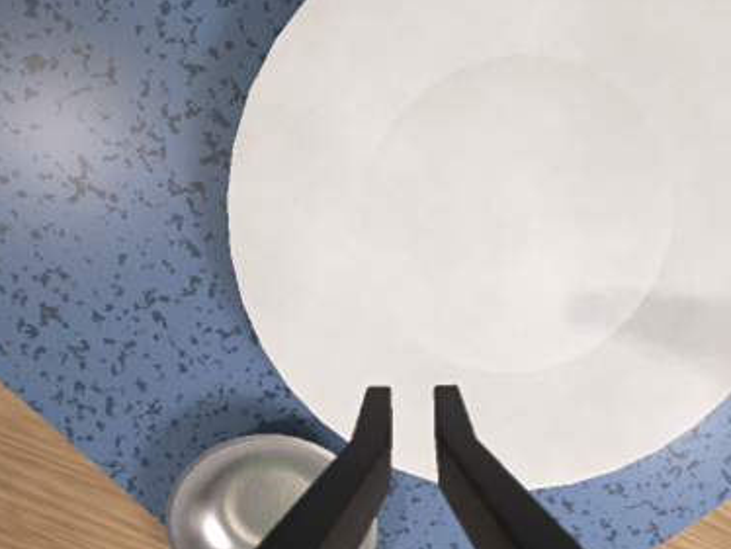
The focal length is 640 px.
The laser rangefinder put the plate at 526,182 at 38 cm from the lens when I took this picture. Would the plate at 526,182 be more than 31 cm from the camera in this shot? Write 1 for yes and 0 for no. 1
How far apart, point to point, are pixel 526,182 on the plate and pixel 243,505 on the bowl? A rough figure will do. I get 28 cm.
